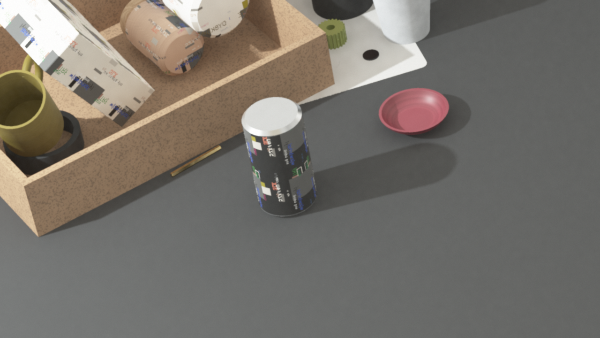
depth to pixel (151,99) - 2.84 metres
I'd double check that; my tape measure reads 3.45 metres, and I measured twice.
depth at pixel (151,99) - 3.45 metres
